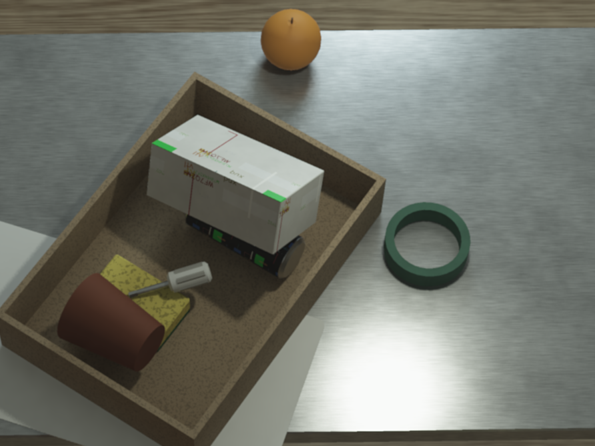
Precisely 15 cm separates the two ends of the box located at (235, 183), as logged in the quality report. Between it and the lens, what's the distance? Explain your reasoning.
Real span ≈ 15.0 cm (from the question)
Edge pixels: (151, 147), (315, 220)
Span in pixels = √((315 - 151)² + (220 - 147)²) = 180 px
Focal length ≈ 1850 px
Distance = focal length · real span / span in pixels = 1850 · 15.0 / 180 = 154.2 cm
